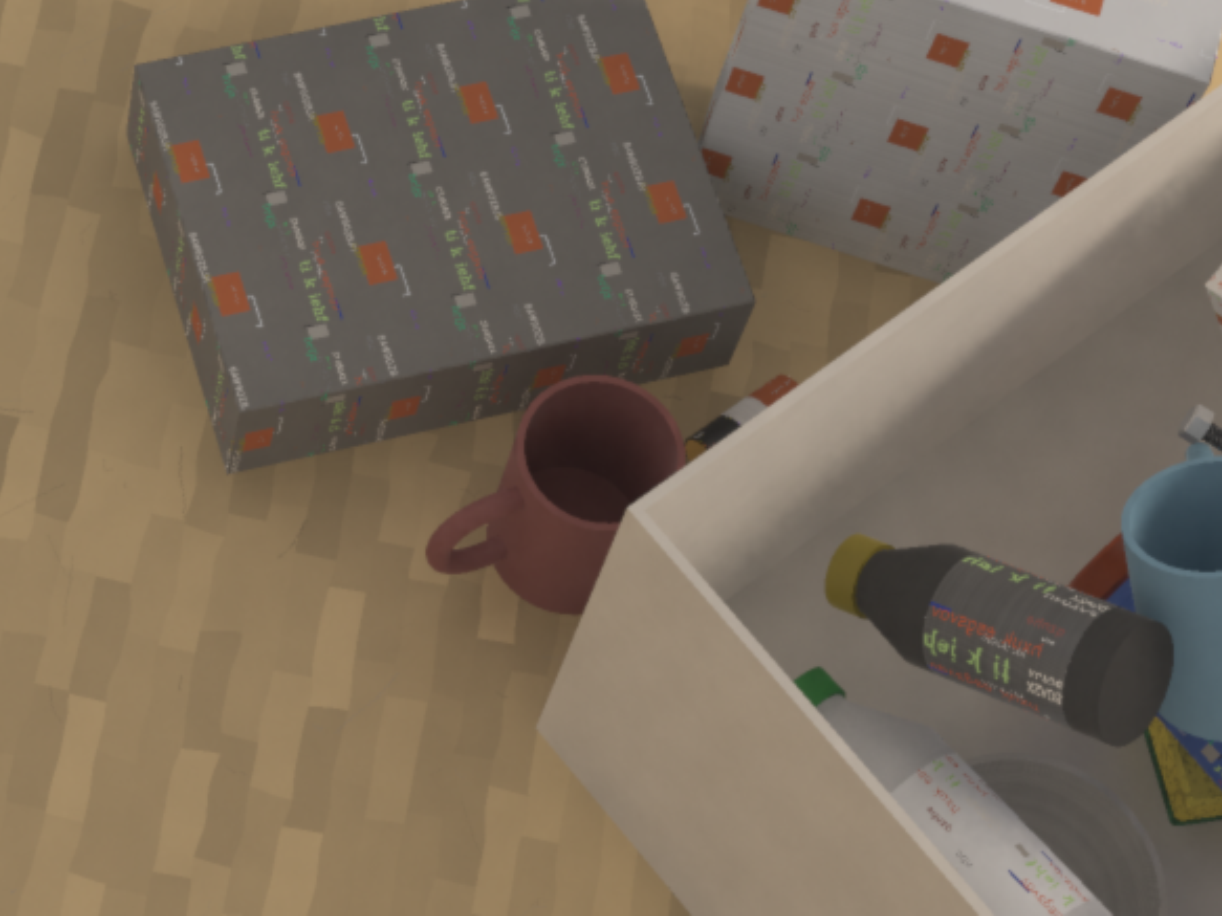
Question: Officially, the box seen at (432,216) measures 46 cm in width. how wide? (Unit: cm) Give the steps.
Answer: Physical size ≈ 46.0 cm (given)
No estimate is needed, so the answer is 46.0 cm.
